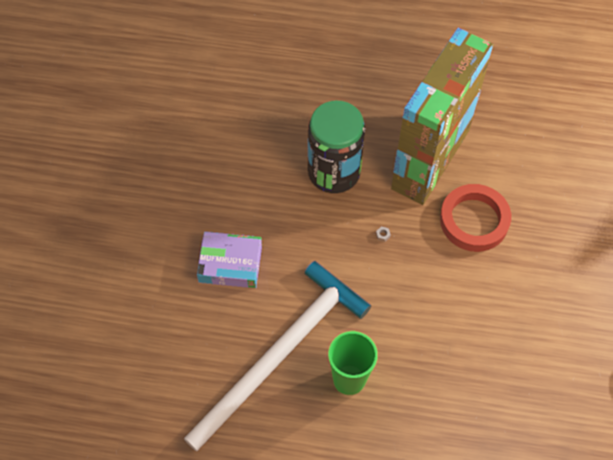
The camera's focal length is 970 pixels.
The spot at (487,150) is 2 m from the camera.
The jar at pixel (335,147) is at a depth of 1.8 m.
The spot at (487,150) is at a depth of 2 m.
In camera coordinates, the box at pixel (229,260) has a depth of 1.8 m.
